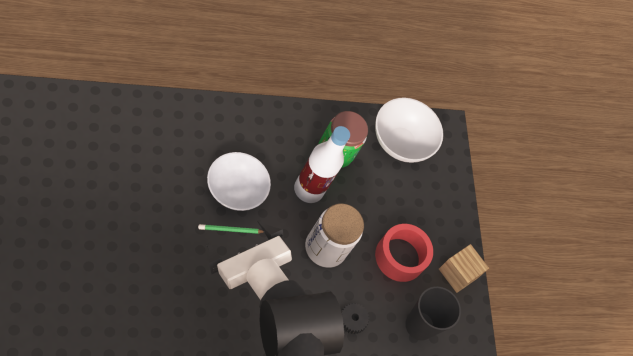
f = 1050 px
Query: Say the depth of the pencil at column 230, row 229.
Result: 1.82 m
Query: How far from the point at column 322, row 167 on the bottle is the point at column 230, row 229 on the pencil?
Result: 0.2 m
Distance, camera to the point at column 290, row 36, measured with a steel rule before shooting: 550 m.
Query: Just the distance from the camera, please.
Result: It looks closer to 2.94 m, so I'd double-check that 550 m.
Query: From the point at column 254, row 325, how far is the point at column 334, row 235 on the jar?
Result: 0.22 m
